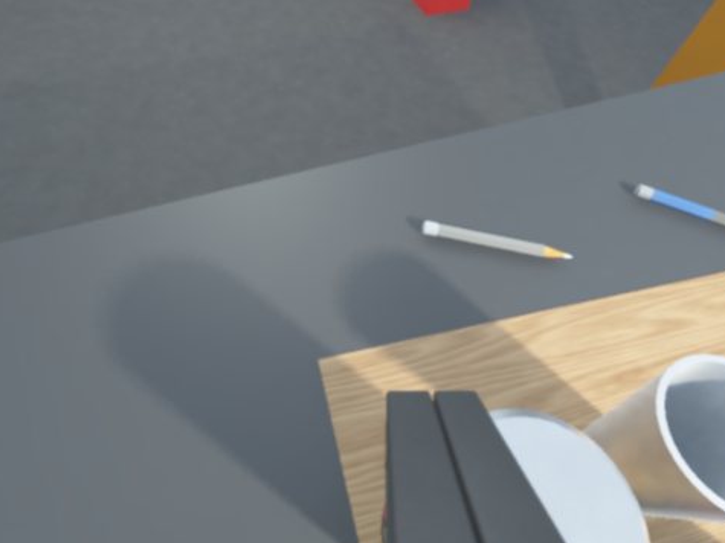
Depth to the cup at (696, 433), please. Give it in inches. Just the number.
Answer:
9.2
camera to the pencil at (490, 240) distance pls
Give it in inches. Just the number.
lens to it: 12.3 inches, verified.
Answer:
12.3
